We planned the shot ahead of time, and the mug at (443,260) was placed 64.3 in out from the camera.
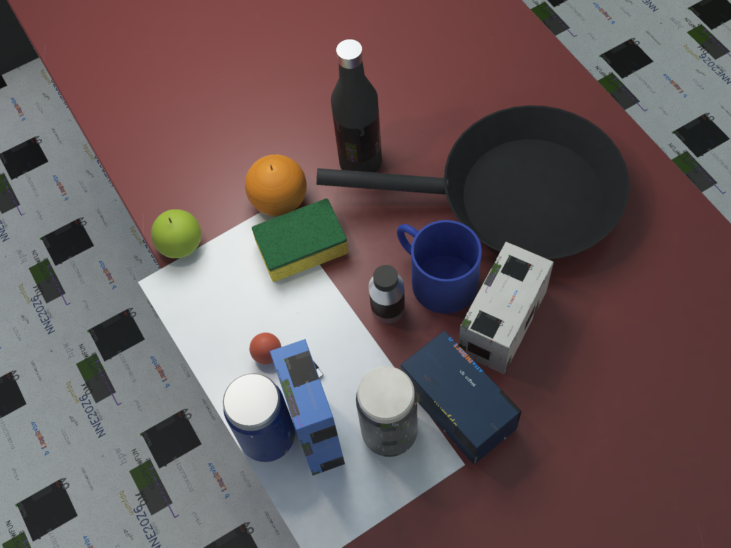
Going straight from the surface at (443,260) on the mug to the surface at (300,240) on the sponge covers 9.6 in.
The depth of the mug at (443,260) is 64.3 in.
